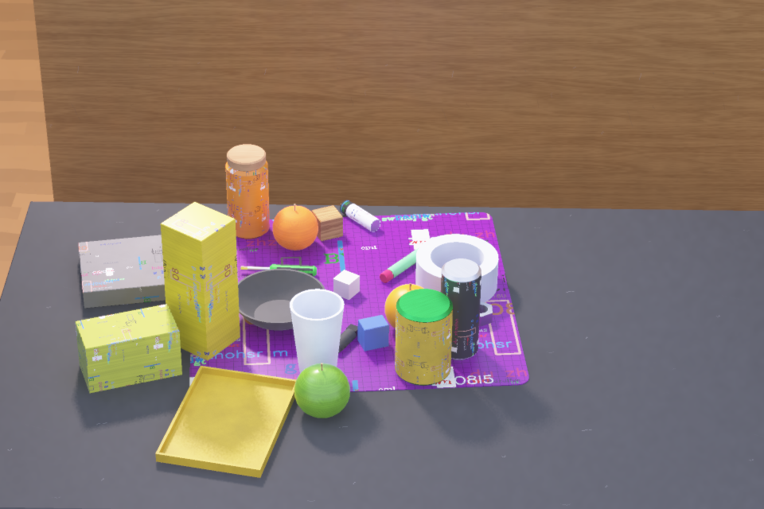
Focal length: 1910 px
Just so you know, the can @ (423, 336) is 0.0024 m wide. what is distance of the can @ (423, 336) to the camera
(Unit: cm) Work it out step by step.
0.0024 m can't be right, so I'll go by the picture.
True size ≈ 7.2 cm
Edges: (396, 336), (451, 337)
Apparent size = √((451 - 396)² + (337 - 336)²) = 55 px
Distance = focal length · true size / apparent size = 1910 · 7.2 / 55 = 250.0 cm
